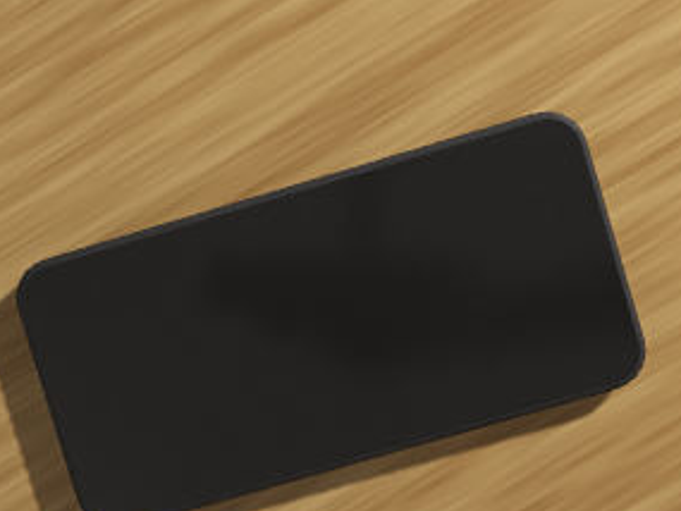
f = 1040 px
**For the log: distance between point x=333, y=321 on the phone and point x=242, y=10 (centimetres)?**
8.3cm.

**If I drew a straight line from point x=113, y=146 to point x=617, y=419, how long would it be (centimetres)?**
14.9cm.

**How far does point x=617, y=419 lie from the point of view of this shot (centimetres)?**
27.3cm.

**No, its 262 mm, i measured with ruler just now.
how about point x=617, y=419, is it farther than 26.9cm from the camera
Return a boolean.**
False

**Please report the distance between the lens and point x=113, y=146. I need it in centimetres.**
25.7cm.

